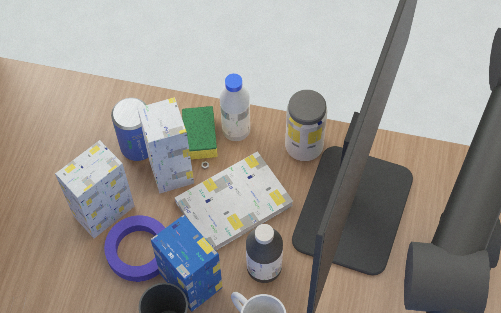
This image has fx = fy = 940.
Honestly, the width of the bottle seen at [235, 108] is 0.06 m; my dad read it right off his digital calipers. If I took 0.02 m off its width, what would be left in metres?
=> 0.04
